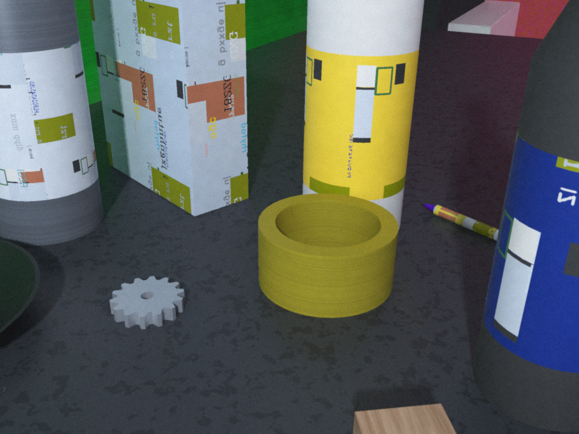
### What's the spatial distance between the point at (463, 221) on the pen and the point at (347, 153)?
0.135 metres

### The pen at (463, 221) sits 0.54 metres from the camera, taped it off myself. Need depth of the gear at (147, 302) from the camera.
0.414 metres

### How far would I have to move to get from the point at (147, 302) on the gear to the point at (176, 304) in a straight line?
0.02 metres

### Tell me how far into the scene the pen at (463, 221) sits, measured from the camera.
0.54 metres

